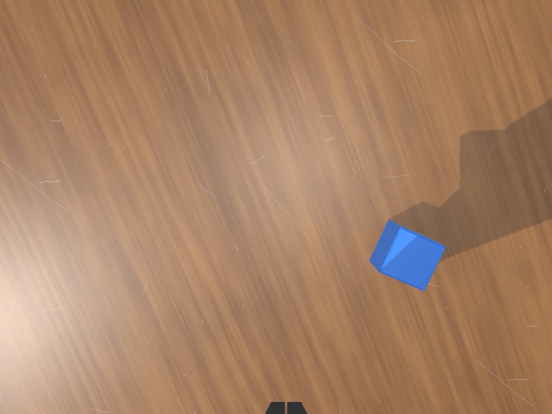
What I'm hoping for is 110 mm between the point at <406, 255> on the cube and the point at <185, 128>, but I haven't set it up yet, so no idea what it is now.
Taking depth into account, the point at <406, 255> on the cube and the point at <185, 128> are 114 mm apart.
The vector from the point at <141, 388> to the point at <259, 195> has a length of 112 mm.
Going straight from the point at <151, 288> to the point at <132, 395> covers 55 mm.
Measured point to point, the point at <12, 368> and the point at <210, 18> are 191 mm apart.
